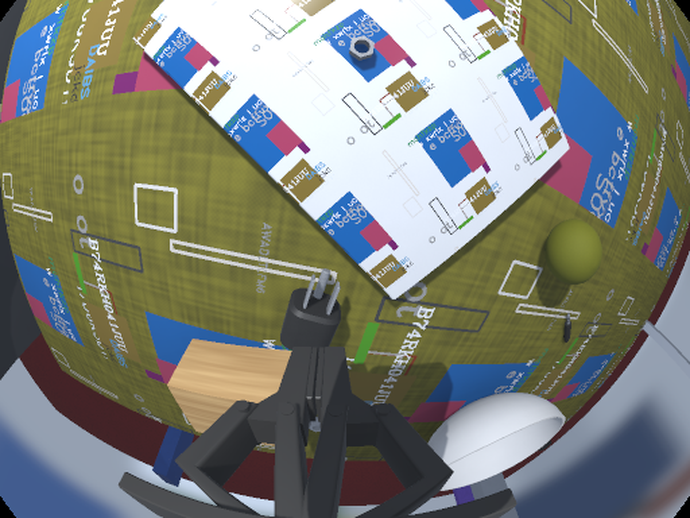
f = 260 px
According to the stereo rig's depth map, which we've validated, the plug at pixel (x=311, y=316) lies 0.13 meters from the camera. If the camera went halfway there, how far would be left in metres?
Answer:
0.065 m
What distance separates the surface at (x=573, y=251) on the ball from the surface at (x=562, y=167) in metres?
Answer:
0.059 m
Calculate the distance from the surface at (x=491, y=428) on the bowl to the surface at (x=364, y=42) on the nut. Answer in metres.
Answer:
0.267 m
